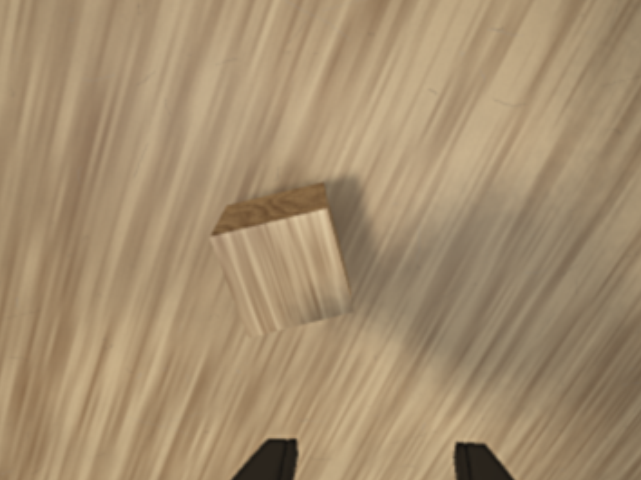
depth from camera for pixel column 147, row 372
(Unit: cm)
~24.2 centimetres
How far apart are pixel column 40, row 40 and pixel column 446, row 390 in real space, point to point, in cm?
~21.9 centimetres
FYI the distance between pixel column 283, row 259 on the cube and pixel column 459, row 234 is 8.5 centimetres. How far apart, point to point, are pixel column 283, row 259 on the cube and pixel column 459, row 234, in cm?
8.5 centimetres
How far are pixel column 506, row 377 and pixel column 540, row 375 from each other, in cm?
~1.9 centimetres
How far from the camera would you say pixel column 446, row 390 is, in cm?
~24.9 centimetres
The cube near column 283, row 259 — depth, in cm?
~18.2 centimetres
